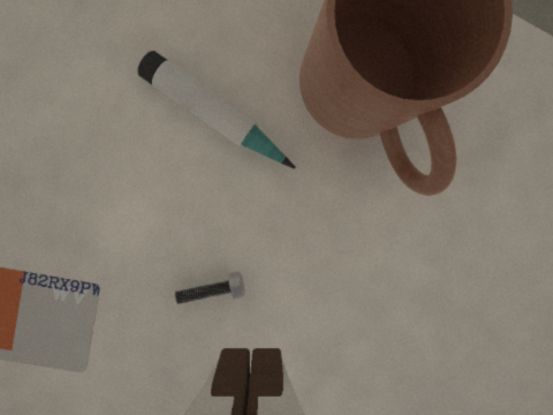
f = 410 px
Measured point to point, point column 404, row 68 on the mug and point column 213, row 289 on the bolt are 169 millimetres apart.
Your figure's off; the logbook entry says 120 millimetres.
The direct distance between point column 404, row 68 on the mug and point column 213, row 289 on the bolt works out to 120 millimetres.
